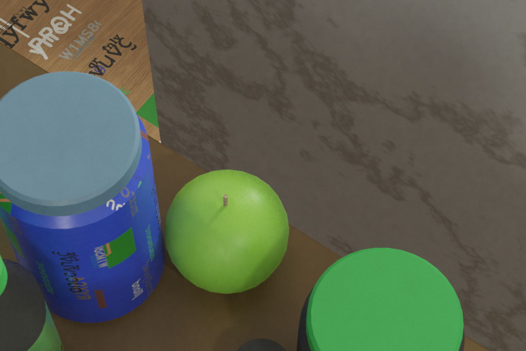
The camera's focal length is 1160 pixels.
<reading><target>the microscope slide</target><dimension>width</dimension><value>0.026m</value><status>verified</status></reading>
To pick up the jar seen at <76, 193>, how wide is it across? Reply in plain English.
It's about 0.08m across.
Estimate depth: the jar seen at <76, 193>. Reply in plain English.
0.57m or so.
